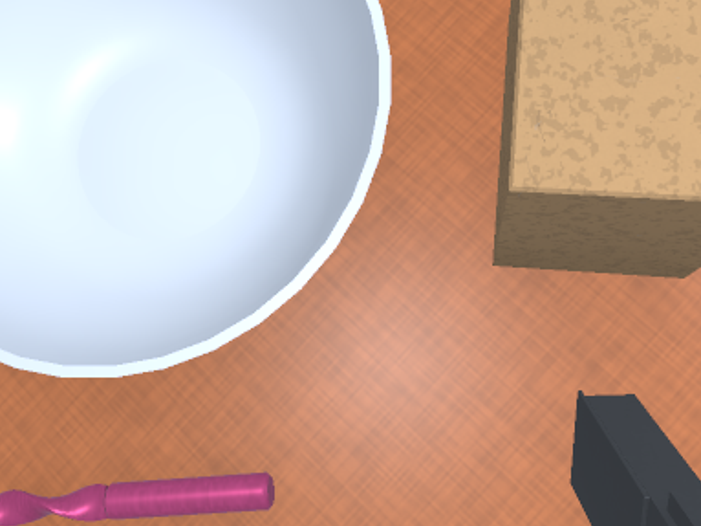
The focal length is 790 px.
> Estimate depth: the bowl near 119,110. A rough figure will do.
26 centimetres
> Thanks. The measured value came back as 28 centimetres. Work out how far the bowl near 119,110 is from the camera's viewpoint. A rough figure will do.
28 centimetres
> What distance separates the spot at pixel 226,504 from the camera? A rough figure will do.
24 centimetres
